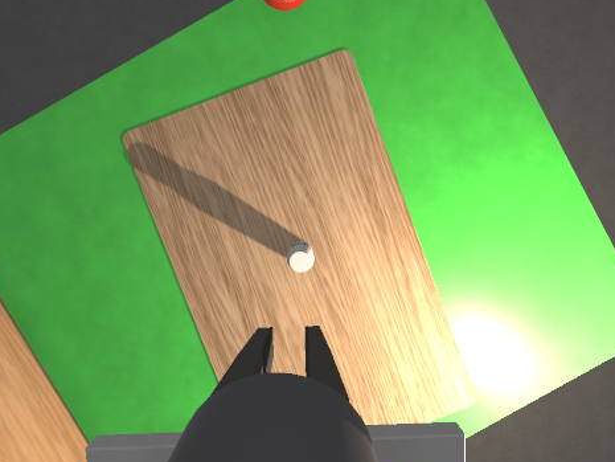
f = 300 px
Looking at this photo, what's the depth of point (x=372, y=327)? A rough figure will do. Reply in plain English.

The depth at point (x=372, y=327) is 54 cm.

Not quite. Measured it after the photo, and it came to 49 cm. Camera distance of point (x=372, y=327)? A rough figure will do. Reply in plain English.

The camera is separated from point (x=372, y=327) by 49 cm.

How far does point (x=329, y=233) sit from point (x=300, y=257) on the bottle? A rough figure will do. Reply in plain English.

Taking depth into account, point (x=300, y=257) on the bottle and point (x=329, y=233) are 11 cm apart.

